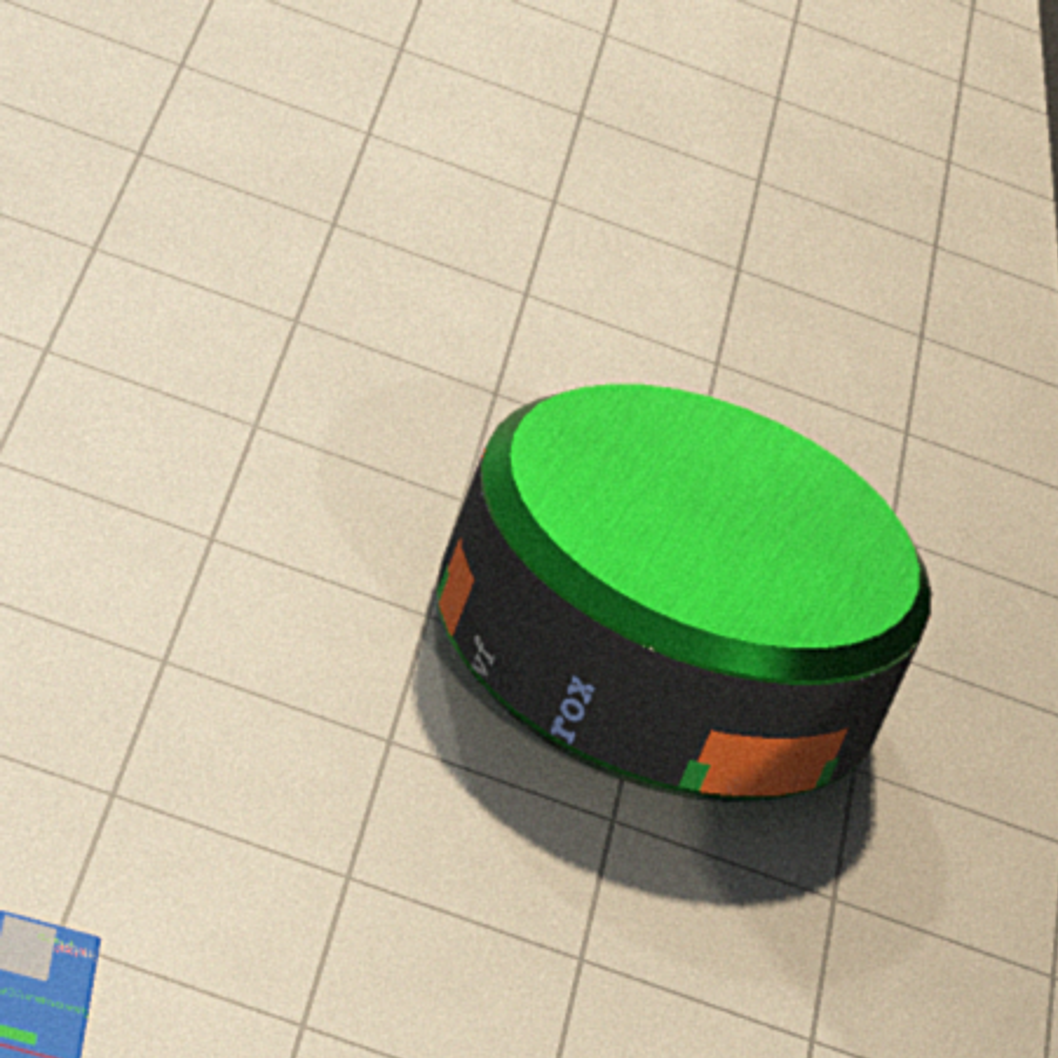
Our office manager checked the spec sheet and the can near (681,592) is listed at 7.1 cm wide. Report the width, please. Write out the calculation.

Physical span = 7.1 cm (as stated)
No estimate is needed, so the answer is 7.1 cm.
